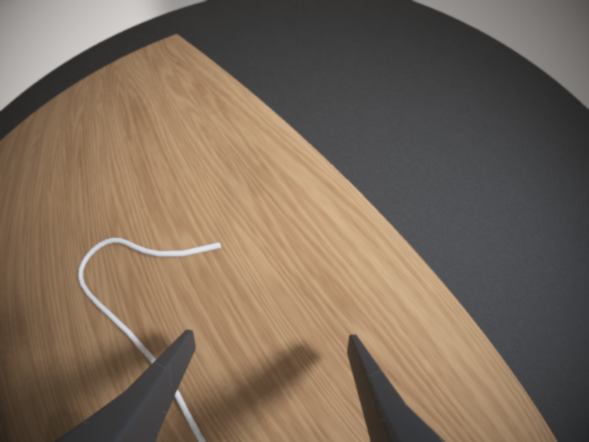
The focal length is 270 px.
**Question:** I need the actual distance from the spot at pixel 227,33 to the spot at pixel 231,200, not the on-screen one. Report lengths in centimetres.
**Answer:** approx. 247.8 cm

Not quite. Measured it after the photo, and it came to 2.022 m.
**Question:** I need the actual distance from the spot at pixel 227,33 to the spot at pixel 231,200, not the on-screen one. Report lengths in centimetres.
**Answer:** 202.2 cm

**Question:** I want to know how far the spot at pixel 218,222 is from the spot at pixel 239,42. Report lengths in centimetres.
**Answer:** approx. 178.2 cm

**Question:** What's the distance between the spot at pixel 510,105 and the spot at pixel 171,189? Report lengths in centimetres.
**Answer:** approx. 182.5 cm

